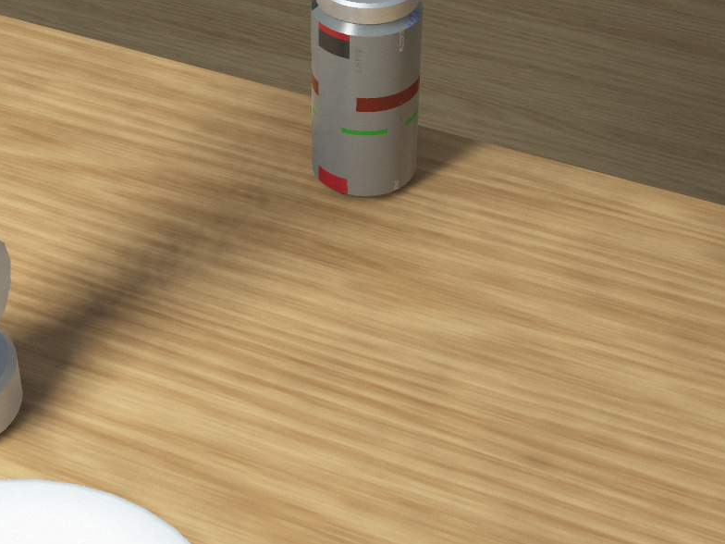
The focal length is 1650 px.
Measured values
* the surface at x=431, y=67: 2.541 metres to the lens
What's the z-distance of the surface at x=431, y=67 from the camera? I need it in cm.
254.1 centimeters
